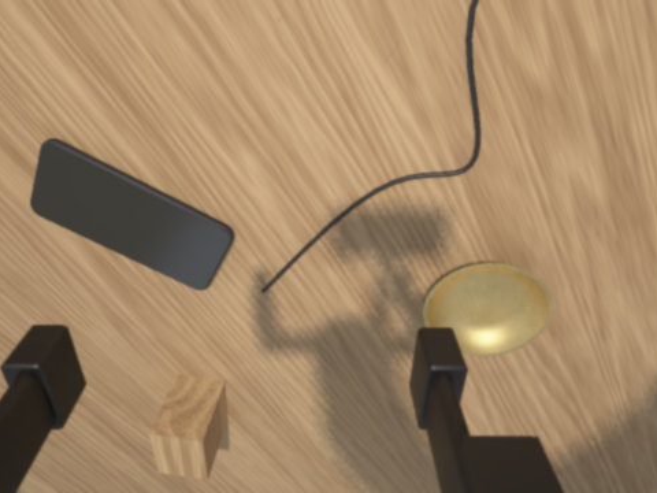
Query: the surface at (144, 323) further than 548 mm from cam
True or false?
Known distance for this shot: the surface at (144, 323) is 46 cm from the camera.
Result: false
